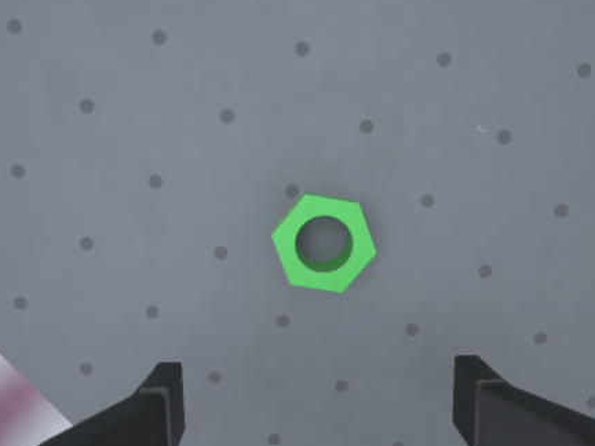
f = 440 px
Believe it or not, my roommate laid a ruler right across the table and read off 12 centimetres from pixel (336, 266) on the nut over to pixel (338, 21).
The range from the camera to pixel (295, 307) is 23.5 centimetres.
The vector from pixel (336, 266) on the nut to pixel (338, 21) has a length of 12 centimetres.
